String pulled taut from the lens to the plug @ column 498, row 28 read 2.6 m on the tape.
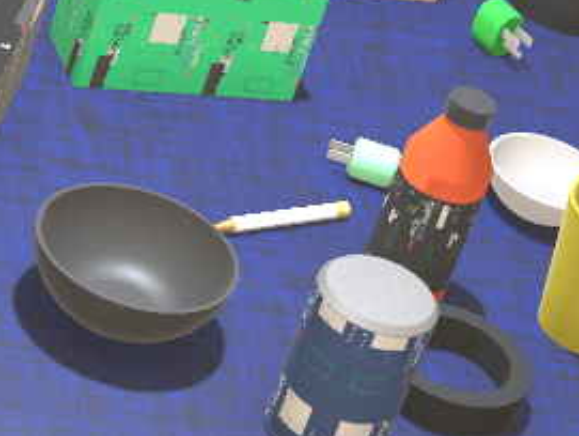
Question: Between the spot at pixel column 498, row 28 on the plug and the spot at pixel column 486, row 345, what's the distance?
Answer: 0.45 m

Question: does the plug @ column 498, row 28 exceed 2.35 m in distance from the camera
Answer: Yes

